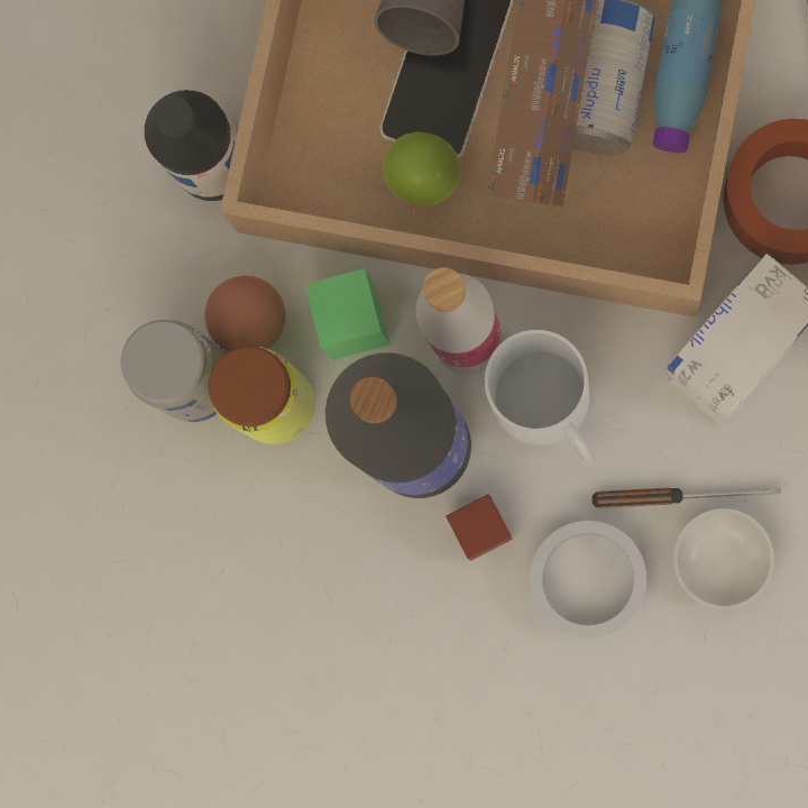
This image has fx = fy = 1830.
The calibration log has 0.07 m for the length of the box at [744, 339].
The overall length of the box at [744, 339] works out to 0.07 m.
